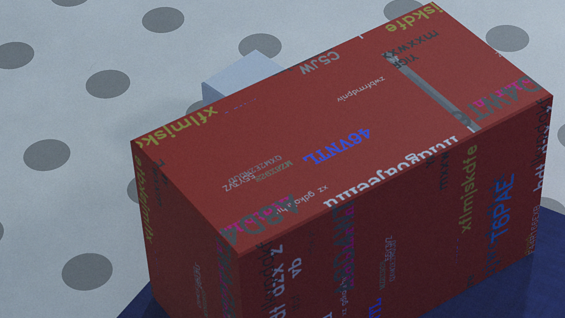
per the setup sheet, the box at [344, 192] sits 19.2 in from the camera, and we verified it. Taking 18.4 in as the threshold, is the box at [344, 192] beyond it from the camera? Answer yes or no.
Yes
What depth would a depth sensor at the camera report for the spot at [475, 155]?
Approximately 20.2 in
